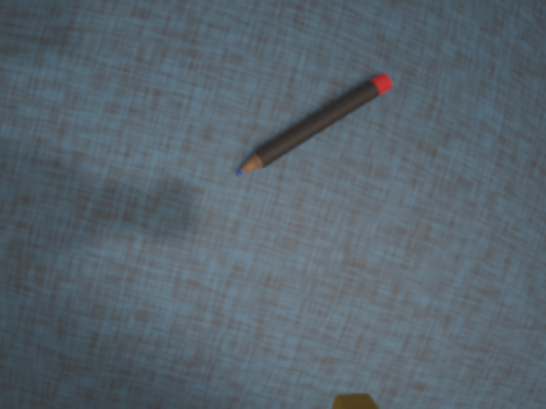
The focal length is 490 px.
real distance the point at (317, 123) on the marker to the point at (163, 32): 11.2 cm
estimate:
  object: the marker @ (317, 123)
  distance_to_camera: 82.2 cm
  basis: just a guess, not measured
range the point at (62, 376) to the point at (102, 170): 14.6 cm
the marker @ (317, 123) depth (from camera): 30.6 cm
